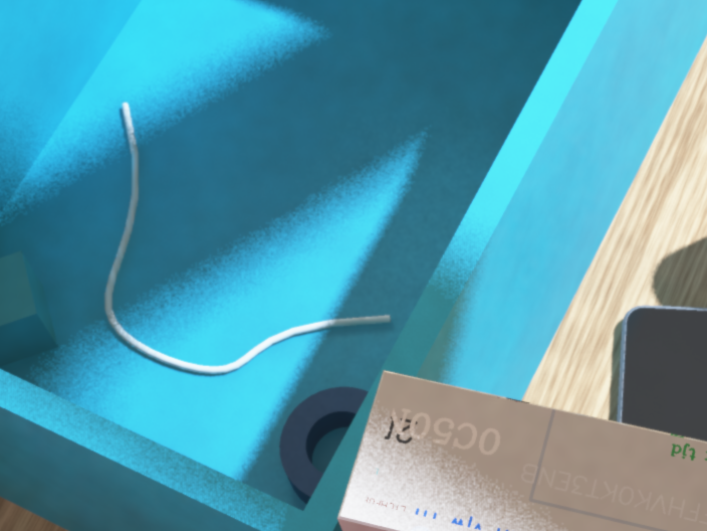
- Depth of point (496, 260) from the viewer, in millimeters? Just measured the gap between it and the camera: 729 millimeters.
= 729
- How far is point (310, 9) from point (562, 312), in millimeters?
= 225
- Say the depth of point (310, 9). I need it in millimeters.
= 976
